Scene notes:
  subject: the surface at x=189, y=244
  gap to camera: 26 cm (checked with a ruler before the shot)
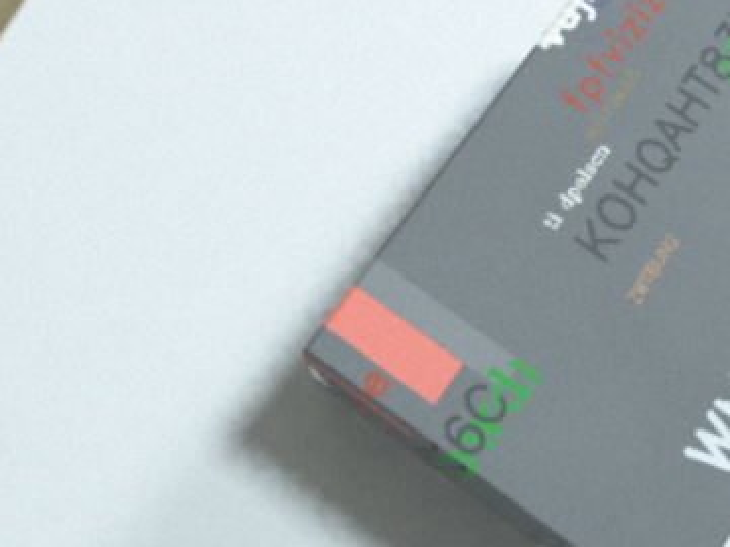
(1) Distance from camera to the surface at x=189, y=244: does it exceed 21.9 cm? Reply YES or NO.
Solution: YES
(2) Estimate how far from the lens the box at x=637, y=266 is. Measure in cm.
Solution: Around 18 cm
